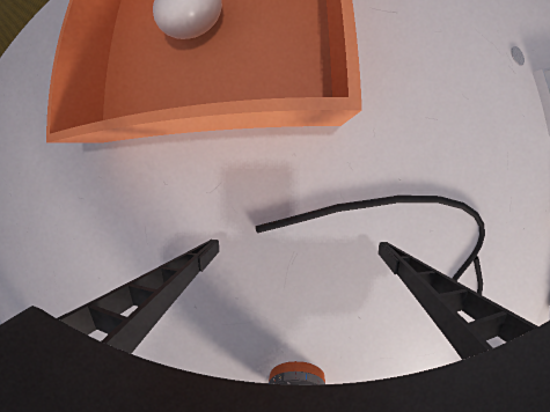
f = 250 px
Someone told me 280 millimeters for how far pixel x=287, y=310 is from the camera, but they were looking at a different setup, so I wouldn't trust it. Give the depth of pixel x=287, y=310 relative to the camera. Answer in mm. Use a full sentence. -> The z-distance from the camera to pixel x=287, y=310 is 217 millimeters.
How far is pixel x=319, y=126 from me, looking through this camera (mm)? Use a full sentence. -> Pixel x=319, y=126 is at a depth of 180 millimeters.
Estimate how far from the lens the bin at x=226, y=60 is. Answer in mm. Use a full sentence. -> Along the camera's viewing axis, the bin at x=226, y=60 is 174 millimeters out.
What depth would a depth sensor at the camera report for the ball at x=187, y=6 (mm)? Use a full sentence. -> Along the camera's viewing axis, the ball at x=187, y=6 is 122 millimeters out.
